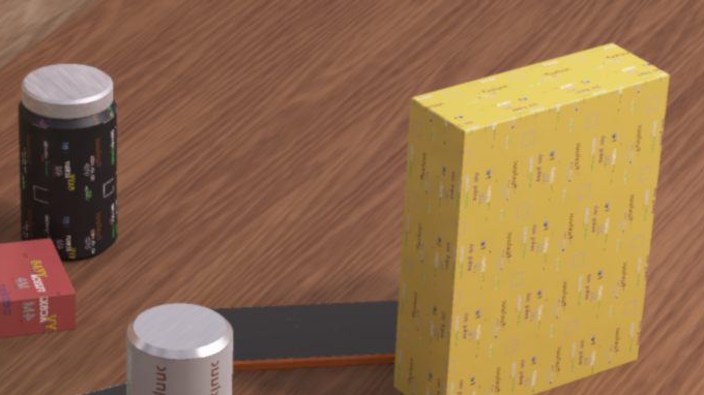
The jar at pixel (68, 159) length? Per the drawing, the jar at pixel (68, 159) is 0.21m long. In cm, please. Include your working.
Actual span = 21.0 cm (as stated)
There's nothing to calculate: the length is 21.0 cm.
